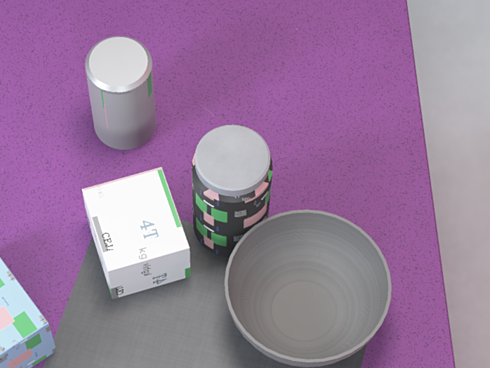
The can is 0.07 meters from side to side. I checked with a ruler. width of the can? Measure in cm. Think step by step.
True span ~ 7.0 cm (as stated)
There's nothing to calculate: the width is 7.0 cm.
